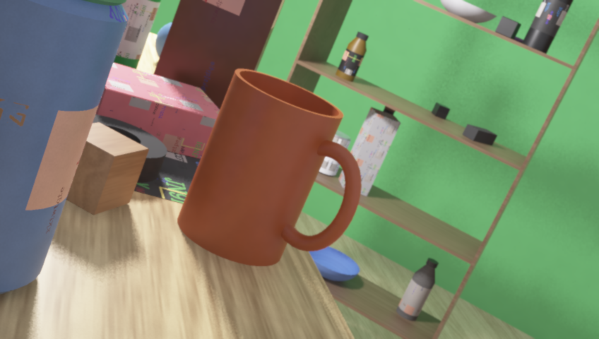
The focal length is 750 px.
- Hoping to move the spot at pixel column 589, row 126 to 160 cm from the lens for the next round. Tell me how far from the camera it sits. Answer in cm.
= 279.3
